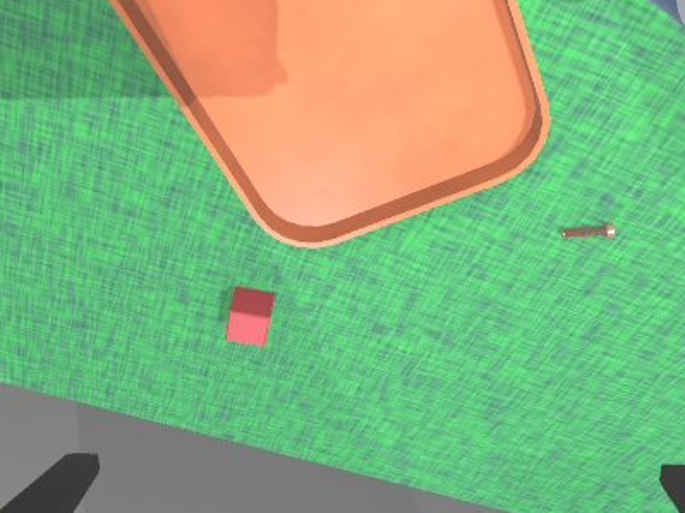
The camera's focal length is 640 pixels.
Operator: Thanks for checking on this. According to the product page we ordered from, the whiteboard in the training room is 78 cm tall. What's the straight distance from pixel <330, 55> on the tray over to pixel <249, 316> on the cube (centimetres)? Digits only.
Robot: 18.1
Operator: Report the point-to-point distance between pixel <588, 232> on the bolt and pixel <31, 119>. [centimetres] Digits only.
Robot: 34.9
